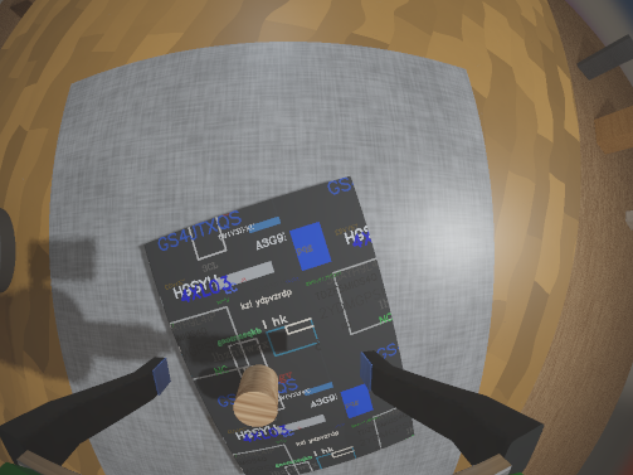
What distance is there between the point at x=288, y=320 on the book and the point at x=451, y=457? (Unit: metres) It's about 0.23 m.
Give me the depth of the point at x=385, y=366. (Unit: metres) About 0.099 m.
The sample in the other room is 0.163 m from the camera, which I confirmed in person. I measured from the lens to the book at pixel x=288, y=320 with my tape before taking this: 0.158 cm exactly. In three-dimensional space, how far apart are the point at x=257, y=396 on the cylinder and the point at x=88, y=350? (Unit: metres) About 0.155 m, straight-line.
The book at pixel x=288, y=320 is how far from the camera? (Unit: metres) It looks closer to 0.158 m, so I'd double-check that 0.158 cm.
